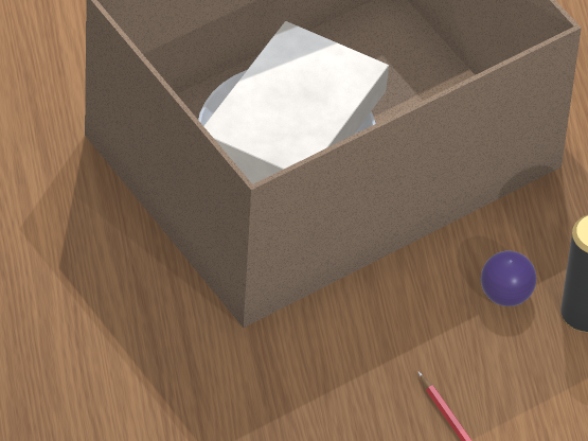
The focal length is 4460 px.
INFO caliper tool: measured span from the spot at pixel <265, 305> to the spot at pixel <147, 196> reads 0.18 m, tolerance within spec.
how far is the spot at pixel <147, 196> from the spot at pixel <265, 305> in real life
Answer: 0.18 m.
